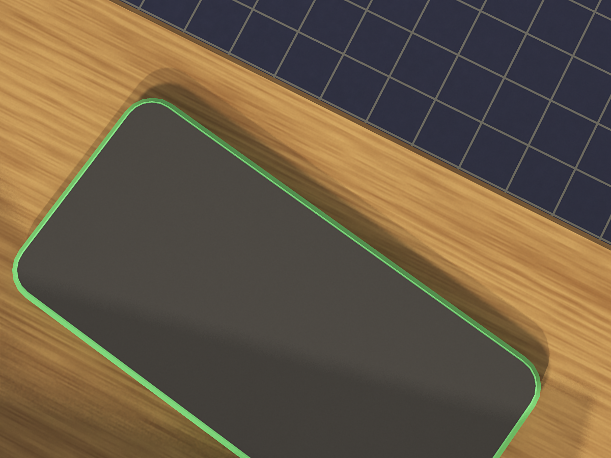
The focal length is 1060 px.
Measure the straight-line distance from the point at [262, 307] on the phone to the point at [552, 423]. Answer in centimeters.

9.7 cm

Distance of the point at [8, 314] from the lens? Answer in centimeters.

33.5 cm

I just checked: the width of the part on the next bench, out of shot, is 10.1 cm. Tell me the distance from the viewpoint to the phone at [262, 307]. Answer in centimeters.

32.6 cm

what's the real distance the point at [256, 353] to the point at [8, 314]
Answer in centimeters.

8 cm

